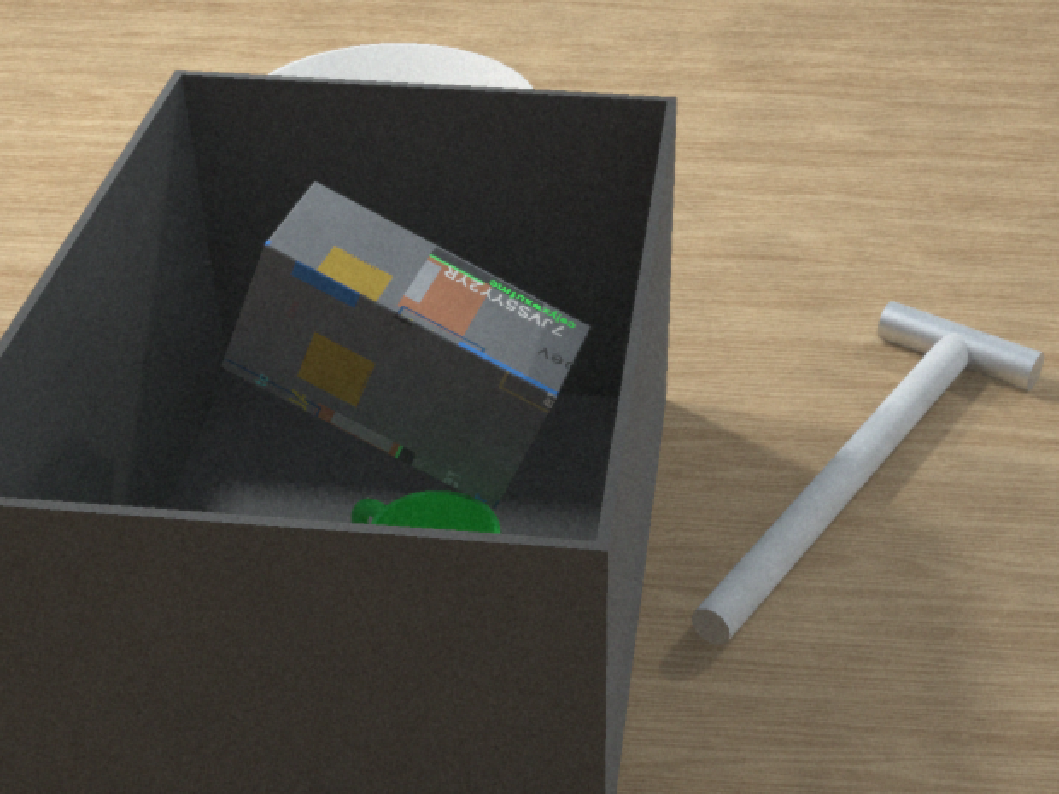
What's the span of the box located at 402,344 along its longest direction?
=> 165 mm
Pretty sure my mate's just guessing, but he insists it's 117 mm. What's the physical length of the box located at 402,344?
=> 165 mm
